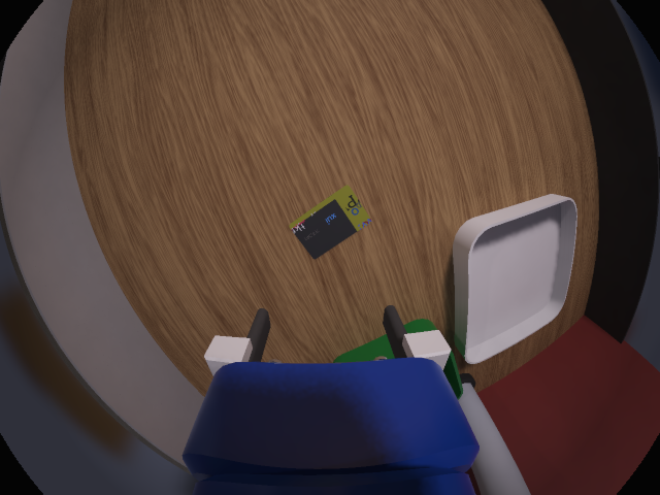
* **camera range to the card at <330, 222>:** 27.8 centimetres
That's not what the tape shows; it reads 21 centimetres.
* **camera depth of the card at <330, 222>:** 21 centimetres
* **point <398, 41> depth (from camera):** 15.7 centimetres
